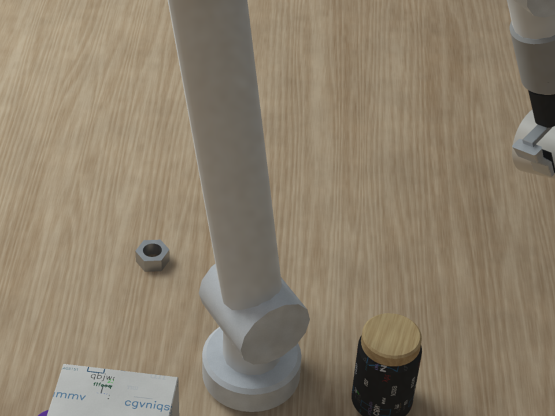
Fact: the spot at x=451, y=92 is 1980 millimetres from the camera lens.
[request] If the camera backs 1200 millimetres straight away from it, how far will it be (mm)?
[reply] Going by the figure you gave, it's 3180 millimetres.
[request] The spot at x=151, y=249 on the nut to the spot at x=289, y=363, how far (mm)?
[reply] 296 millimetres
